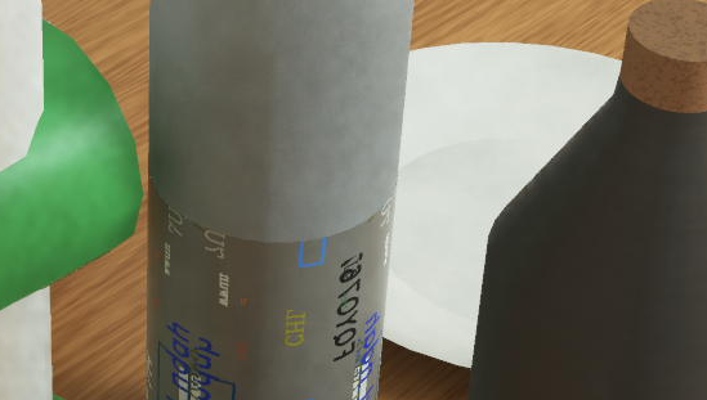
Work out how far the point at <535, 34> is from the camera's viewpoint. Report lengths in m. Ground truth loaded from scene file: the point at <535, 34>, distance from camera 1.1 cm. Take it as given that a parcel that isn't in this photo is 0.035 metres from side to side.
About 1.13 metres, going by the photo. Is 1.1 cm a typo?

